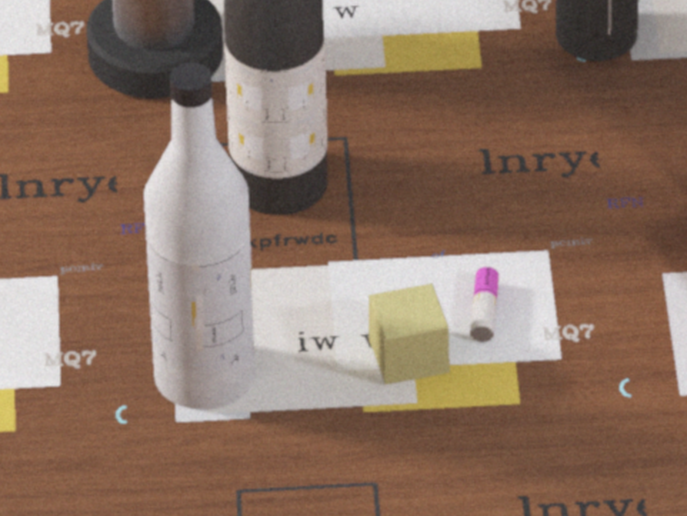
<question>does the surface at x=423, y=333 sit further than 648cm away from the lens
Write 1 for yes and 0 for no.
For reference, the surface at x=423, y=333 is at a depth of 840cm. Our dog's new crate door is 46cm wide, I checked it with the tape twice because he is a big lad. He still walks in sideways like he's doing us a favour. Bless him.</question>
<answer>1</answer>
